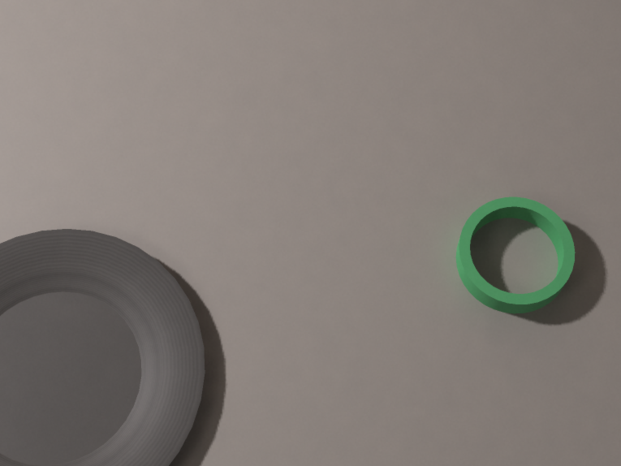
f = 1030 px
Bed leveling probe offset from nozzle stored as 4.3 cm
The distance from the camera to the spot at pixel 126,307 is 84.7 cm.
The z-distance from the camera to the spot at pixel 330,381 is 82.7 cm.
